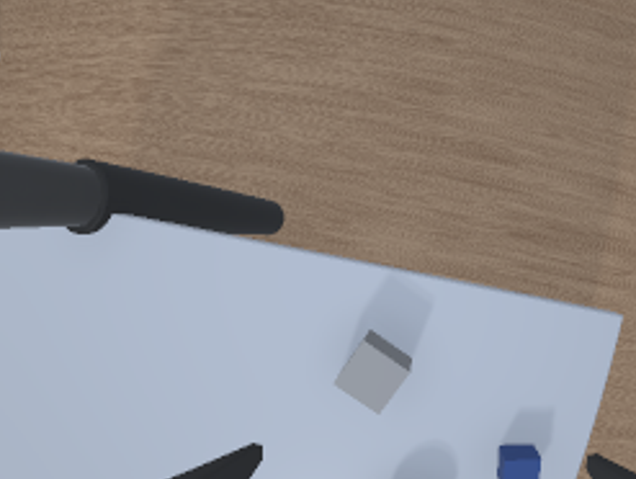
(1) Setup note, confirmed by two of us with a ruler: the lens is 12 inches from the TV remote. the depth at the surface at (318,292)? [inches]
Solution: 18.8 inches.
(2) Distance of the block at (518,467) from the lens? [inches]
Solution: 15.4 inches.
